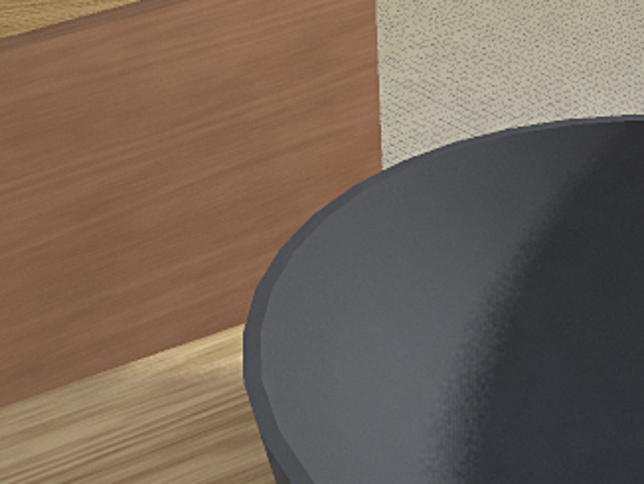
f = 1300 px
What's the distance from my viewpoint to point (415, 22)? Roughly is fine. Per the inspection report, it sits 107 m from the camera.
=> Roughly 107 inches. The 107 m figure must have the wrong number or unit.
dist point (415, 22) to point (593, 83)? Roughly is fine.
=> Roughly 18 inches
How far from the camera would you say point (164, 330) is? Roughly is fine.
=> Roughly 34 inches
